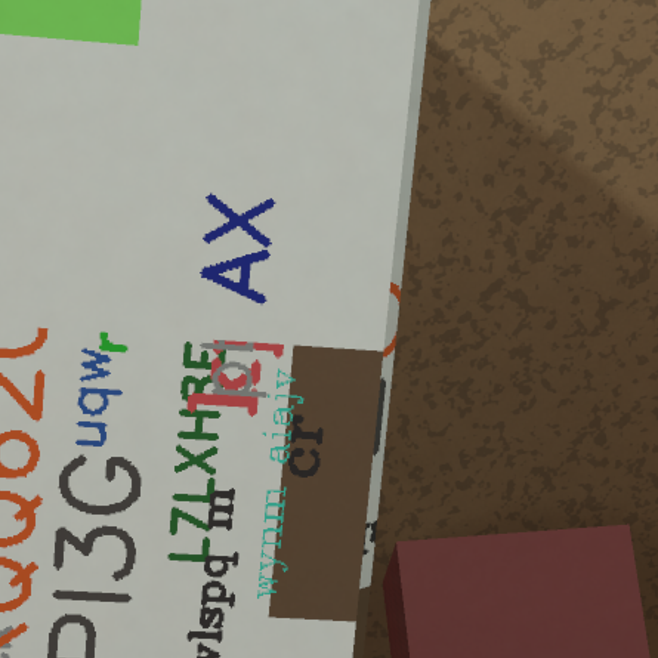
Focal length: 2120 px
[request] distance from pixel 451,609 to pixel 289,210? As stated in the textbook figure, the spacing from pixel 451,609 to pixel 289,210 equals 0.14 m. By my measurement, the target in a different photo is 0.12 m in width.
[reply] 0.14 m
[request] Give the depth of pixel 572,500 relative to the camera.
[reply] 0.353 m
